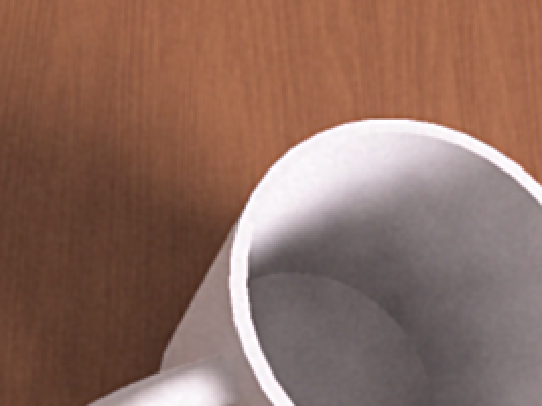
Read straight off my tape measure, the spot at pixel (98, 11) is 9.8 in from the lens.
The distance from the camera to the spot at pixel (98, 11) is 9.8 in.
